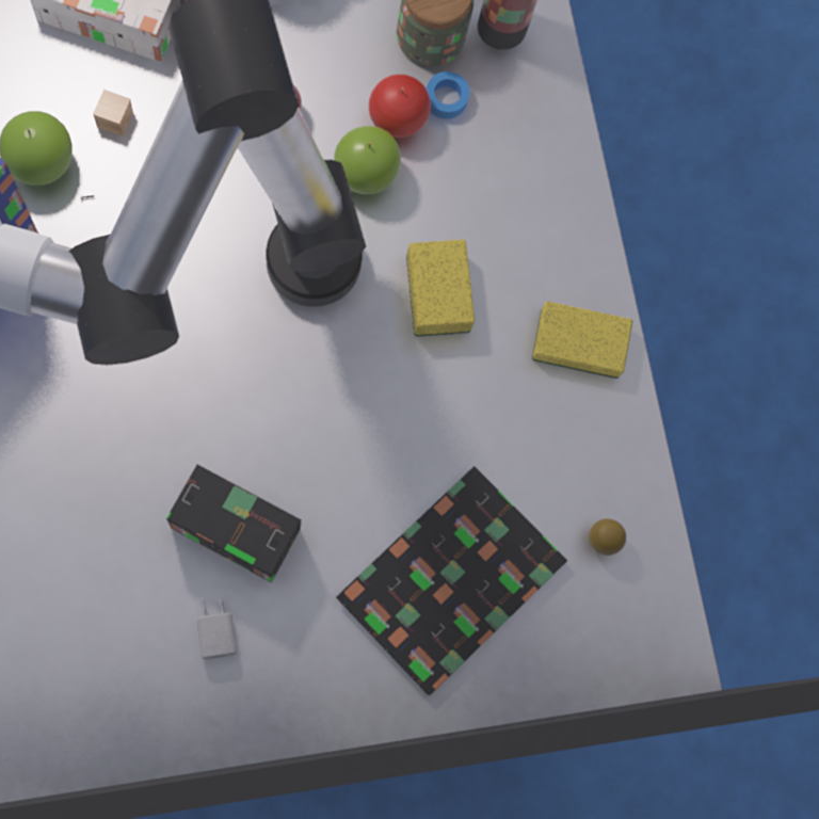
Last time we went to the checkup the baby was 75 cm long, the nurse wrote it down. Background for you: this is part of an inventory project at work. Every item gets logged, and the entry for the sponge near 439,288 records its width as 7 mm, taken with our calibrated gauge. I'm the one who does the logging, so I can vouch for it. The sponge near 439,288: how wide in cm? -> 7 mm can't be right. It looks like about 7 cm.
